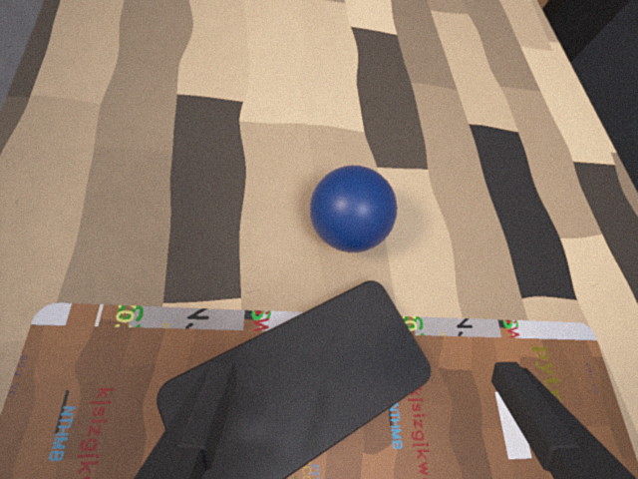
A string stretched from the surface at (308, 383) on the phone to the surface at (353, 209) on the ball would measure 10.2 centimetres.
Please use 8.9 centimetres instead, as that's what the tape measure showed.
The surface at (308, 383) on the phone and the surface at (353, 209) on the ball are 8.9 centimetres apart.
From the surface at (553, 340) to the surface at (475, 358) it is 5.8 centimetres.
